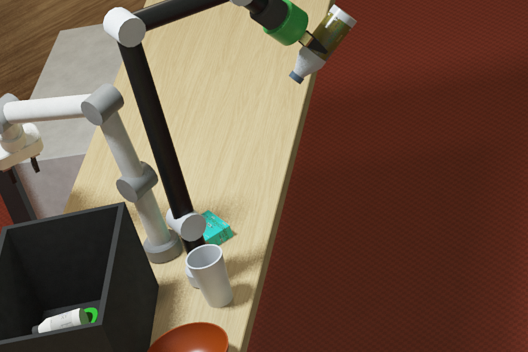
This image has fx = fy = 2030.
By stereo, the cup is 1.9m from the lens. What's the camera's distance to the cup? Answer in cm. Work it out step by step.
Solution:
Distance ≈ 190.0 cm (your figure)
There's nothing to calculate: the depth is 190.0 cm.
